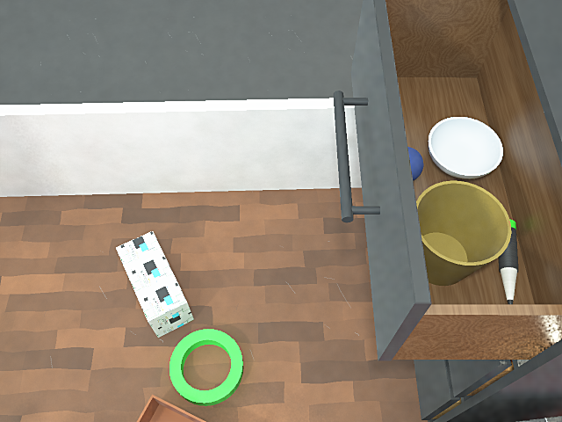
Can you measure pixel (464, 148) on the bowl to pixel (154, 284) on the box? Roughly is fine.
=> Roughly 48 cm.
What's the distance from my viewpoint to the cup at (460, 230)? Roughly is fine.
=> Roughly 54 cm.
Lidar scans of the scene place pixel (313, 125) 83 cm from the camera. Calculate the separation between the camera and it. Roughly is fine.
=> 83 cm.
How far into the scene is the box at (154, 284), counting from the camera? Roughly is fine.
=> Roughly 80 cm.
